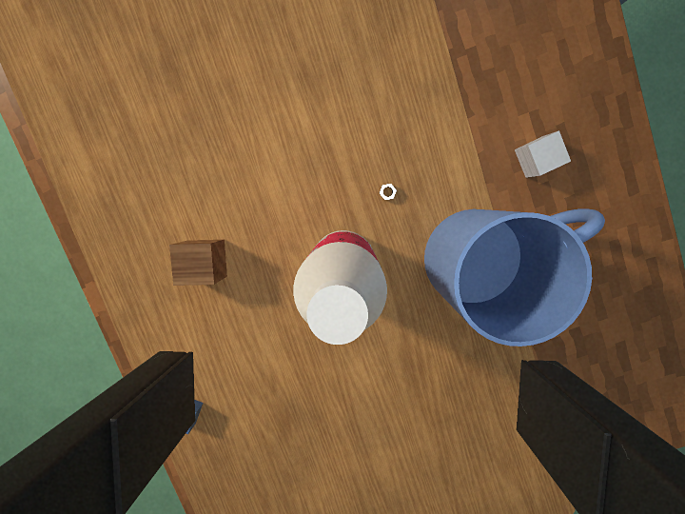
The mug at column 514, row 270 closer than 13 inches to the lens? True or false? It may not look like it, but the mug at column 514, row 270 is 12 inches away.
true
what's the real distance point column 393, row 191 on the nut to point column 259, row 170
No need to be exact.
4 inches
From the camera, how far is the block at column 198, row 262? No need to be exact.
11 inches
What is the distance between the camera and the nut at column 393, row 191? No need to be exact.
12 inches
